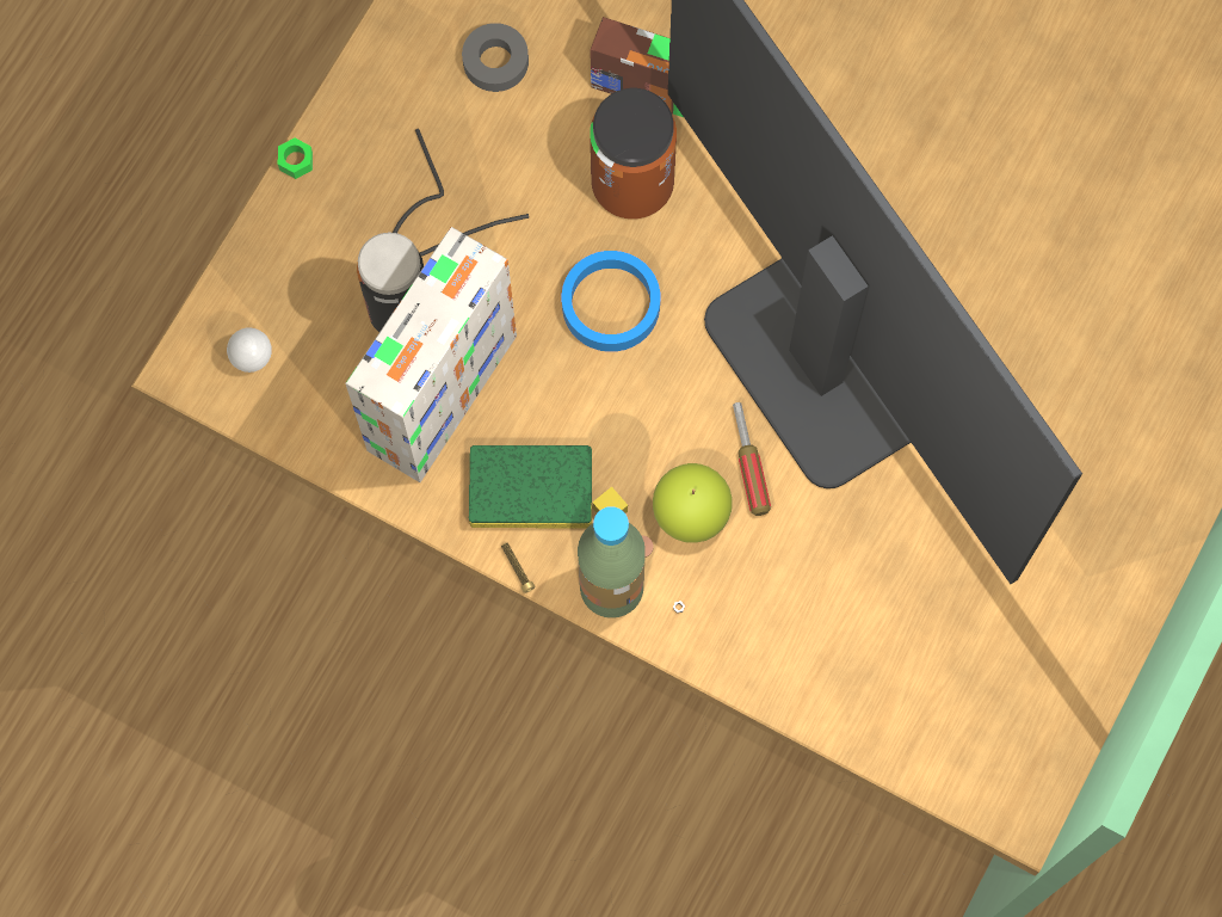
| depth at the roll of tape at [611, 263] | 257 cm. |
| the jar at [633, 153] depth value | 246 cm. |
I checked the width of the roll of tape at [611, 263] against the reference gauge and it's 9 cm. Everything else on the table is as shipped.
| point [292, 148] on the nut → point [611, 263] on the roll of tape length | 33 cm. |
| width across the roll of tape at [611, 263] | 9 cm. |
